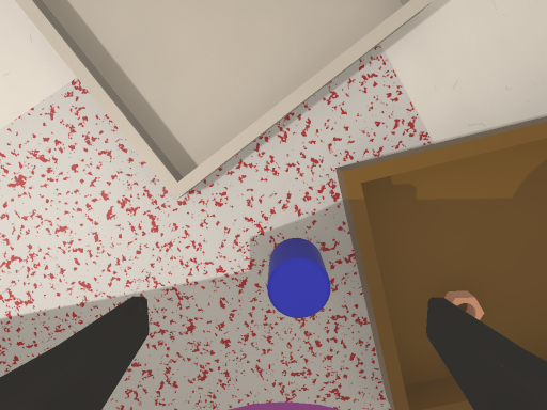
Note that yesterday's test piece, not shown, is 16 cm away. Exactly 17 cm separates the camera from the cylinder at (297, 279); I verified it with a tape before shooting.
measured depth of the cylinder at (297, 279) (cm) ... 17
